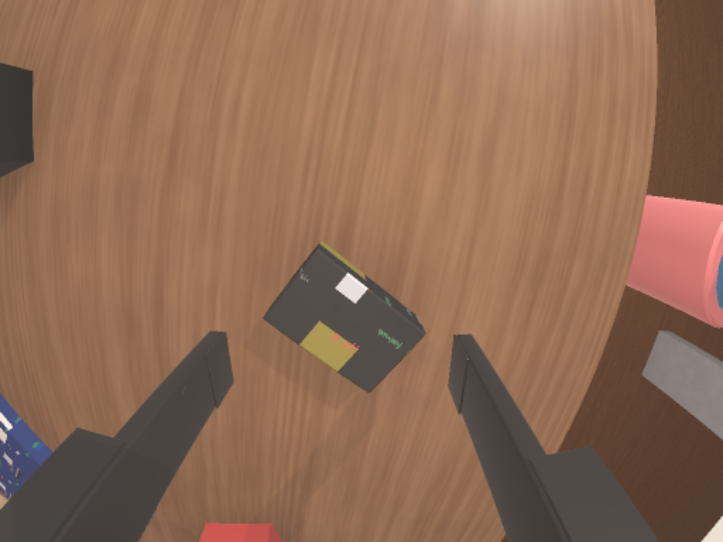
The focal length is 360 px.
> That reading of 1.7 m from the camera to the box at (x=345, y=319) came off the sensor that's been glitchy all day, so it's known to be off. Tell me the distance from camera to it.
approx. 0.15 m
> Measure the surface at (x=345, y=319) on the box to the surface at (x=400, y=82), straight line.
approx. 0.11 m
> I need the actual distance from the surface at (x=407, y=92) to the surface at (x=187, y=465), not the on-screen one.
approx. 0.26 m
